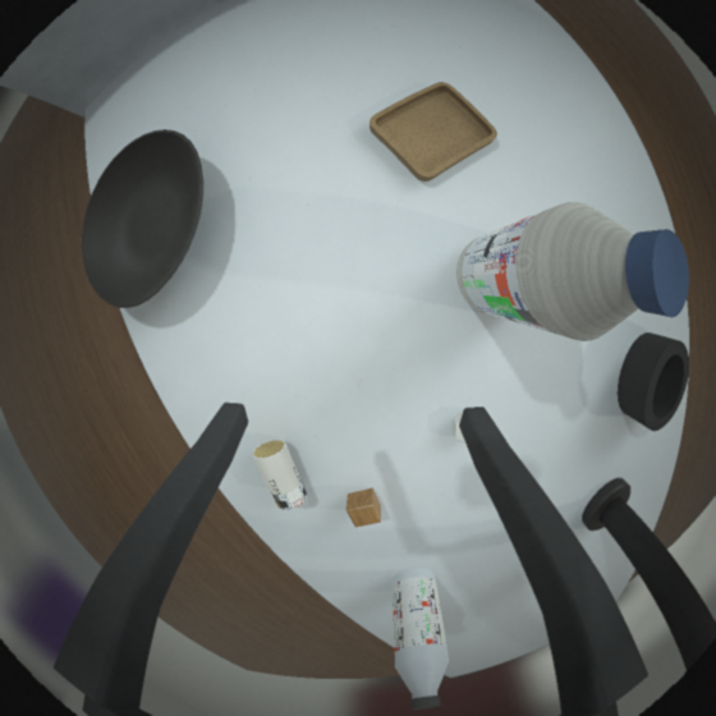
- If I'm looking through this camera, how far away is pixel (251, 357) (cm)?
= 23.3
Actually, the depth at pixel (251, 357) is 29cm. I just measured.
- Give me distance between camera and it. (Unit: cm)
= 29
